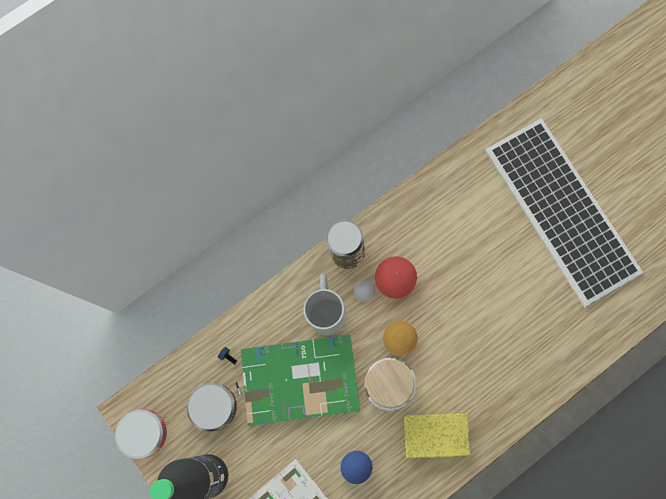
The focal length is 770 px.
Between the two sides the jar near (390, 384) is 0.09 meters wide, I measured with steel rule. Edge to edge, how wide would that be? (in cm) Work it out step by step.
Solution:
Actual size = 9.0 cm (your figure)
No estimate is needed, so the answer is 9.0 cm.
